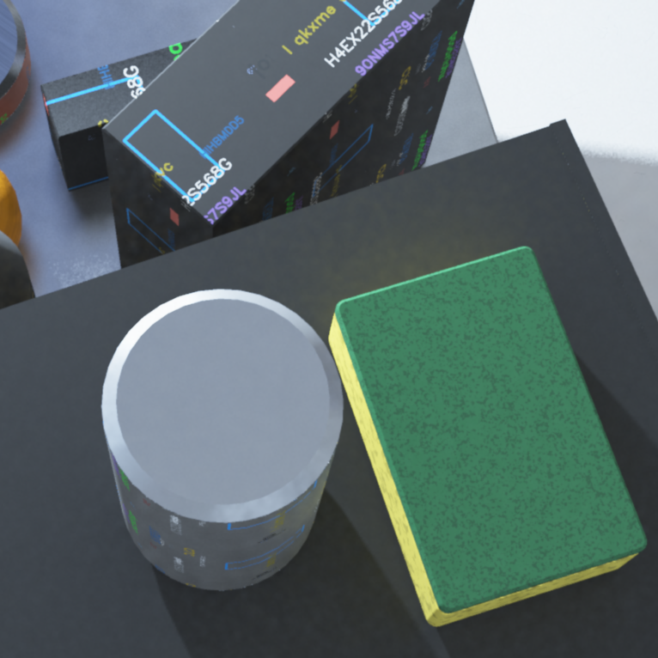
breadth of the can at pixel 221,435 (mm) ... 64
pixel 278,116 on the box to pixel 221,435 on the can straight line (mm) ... 240
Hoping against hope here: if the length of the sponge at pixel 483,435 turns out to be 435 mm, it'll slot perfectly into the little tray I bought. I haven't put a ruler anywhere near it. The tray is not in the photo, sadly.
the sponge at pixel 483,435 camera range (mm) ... 556
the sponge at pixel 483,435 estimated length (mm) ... 109
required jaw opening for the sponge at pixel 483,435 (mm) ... 74
